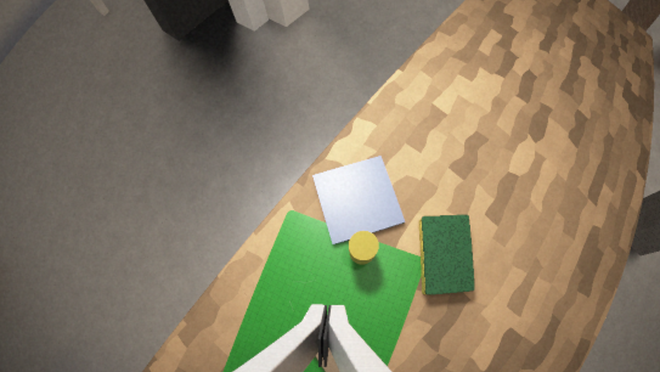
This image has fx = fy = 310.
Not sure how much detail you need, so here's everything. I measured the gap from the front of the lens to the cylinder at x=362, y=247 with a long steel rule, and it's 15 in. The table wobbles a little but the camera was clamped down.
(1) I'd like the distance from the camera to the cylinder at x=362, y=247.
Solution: 15 in, going by the figure you gave.
